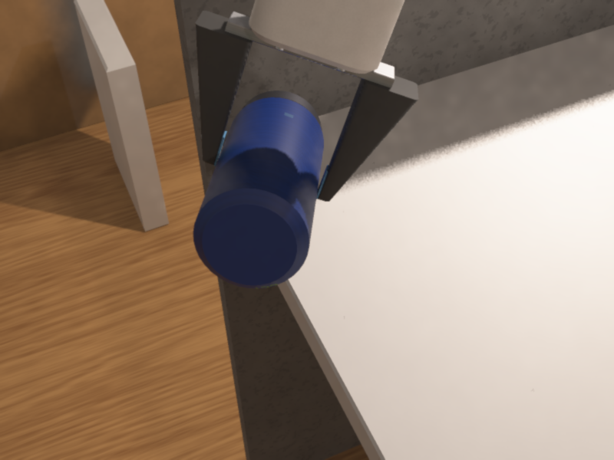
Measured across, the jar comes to 6 centimeters.
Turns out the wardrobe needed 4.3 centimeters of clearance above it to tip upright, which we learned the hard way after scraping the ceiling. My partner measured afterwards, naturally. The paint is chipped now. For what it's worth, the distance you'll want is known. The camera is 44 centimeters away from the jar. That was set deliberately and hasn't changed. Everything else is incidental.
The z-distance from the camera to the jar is 44 centimeters.
